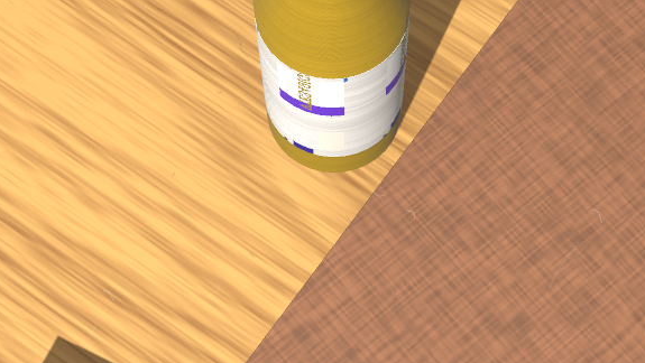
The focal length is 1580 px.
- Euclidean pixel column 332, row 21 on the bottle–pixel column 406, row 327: 12.3 cm
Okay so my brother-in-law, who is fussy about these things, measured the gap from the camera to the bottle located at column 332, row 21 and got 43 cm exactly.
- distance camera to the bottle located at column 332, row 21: 43 cm
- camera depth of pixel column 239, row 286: 51.3 cm
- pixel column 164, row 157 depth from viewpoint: 52.9 cm
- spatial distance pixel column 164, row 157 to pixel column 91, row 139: 2.5 cm
